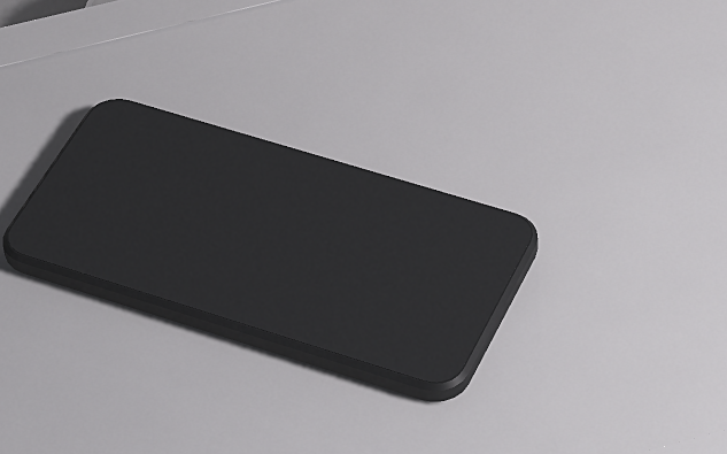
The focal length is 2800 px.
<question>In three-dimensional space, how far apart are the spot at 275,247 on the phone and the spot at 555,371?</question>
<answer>approximately 9 cm</answer>
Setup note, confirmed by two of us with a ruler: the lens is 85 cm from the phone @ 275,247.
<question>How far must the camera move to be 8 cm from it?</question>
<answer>77 cm</answer>
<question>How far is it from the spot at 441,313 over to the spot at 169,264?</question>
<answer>approximately 8 cm</answer>
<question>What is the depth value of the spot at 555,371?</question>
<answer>approximately 82 cm</answer>
